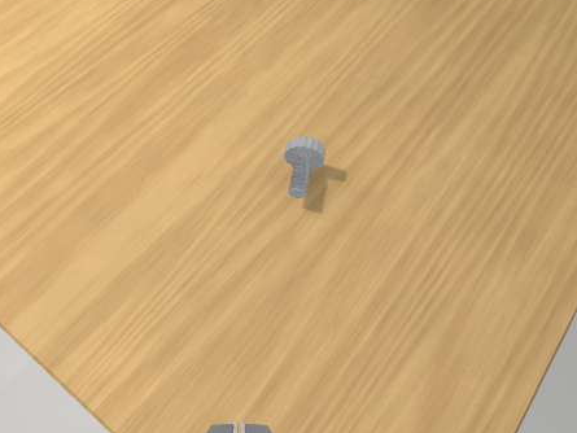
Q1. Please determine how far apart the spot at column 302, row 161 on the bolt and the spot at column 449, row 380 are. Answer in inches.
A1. 6.5 in

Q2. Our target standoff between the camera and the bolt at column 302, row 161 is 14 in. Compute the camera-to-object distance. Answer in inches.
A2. 14.2 in

